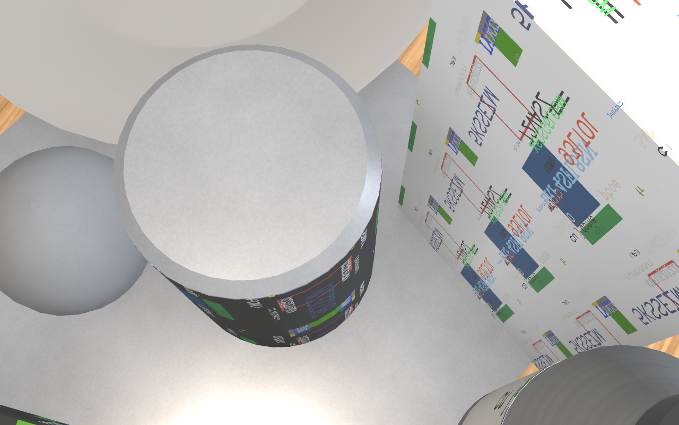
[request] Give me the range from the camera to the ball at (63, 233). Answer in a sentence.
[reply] Relative to the camera, the ball at (63, 233) sits at a depth of 26.3 centimetres.
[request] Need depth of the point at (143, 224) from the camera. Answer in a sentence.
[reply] The camera is separated from the point at (143, 224) by 21 centimetres.
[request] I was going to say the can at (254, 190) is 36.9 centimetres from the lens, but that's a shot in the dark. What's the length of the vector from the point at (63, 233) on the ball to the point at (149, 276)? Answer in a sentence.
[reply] The point at (63, 233) on the ball and the point at (149, 276) are 6.1 centimetres apart.
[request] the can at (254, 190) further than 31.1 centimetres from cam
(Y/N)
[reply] N.
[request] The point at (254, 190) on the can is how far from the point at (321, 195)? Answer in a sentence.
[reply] The vector from the point at (254, 190) on the can to the point at (321, 195) has a length of 1.8 centimetres.
